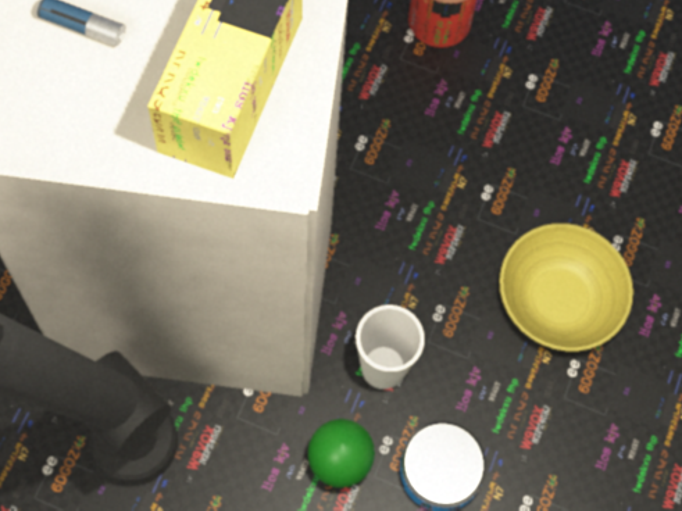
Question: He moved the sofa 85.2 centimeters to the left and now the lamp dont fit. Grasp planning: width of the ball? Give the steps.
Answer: Distance from the camera ≈ 134.8 cm
Edge pixels: (309, 453), (374, 453)
Size in the image = 374 - 309 = 65 px
Focal length ≈ 1370 px
Real size = distance from the camera · size in the image / focal length = 134.8 · 65 / 1370 = 6.4 cm
